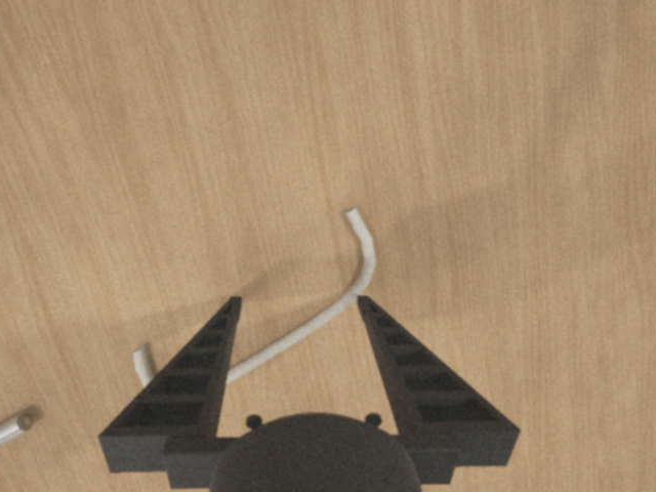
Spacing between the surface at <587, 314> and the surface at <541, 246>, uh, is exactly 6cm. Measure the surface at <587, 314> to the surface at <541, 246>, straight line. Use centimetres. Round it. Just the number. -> 6
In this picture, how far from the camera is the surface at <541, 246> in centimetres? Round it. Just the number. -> 22
